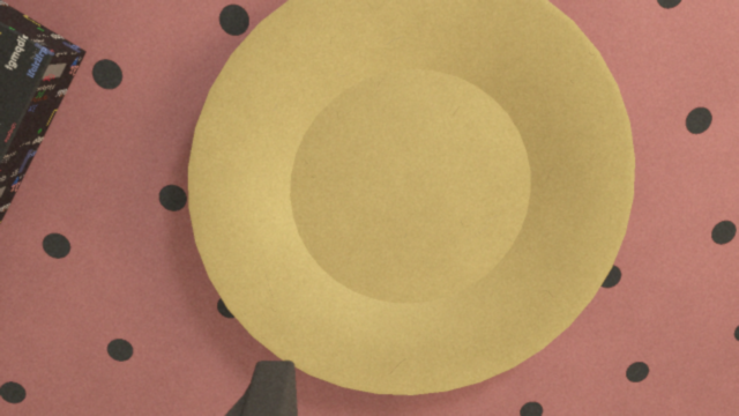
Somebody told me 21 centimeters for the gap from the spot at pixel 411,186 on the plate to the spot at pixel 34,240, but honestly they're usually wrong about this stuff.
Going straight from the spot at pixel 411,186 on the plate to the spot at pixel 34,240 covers 17.6 centimeters.
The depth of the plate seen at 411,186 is 26.1 centimeters.
